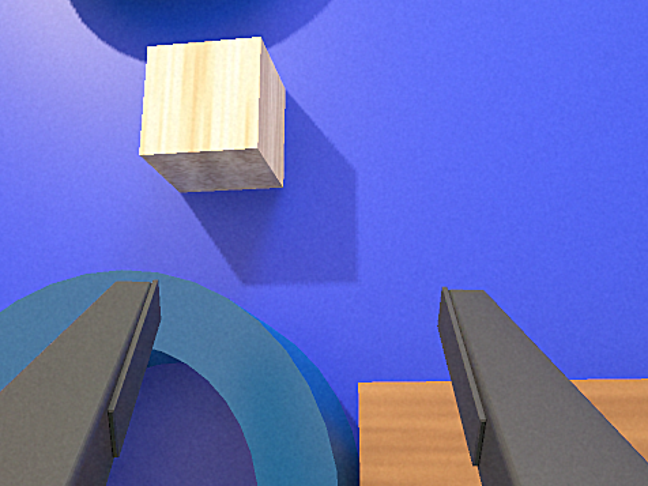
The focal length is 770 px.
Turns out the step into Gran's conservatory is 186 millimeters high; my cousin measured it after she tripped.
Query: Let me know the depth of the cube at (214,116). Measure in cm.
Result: 21.7 cm
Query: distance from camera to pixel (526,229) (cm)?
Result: 23 cm
